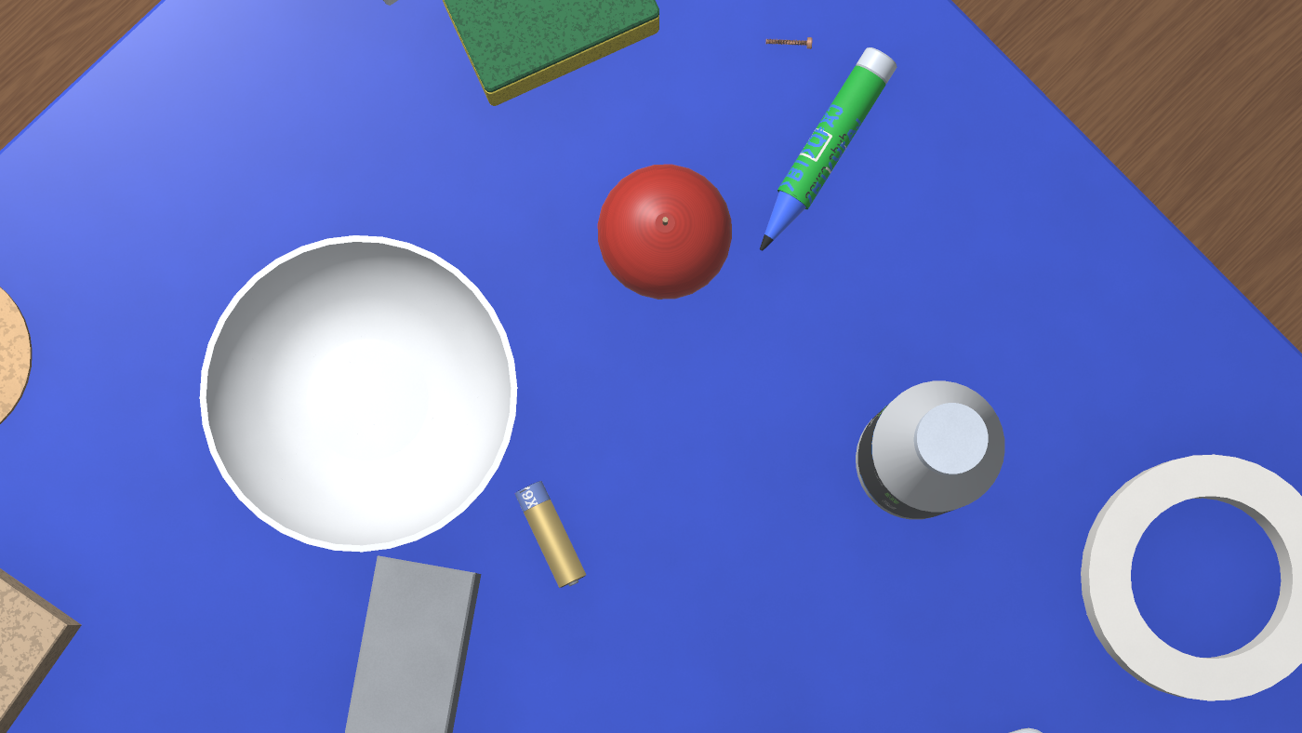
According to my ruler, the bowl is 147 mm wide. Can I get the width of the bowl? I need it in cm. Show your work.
Physical size ≈ 14.7 cm (given)
So the width is 14.7 cm.
